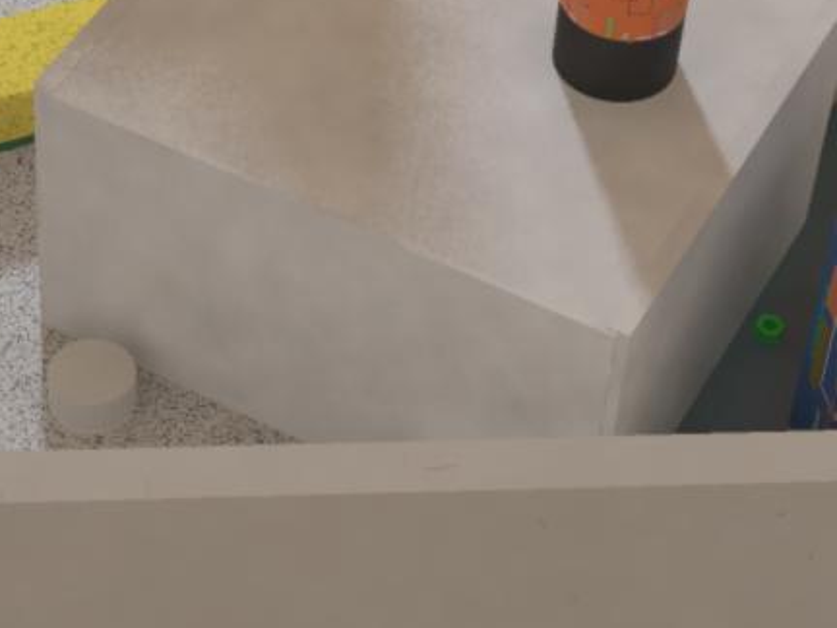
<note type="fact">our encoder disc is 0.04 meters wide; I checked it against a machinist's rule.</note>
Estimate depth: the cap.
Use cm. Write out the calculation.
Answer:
True span ≈ 4.2 cm
Opposite edges: (49, 385), (134, 385)
Span in the image = 134 - 49 = 85 px
Focal length ≈ 3190 px
Distance = focal length * true span / span in the image = 3190 * 4.2 / 85 = 157.6 cm
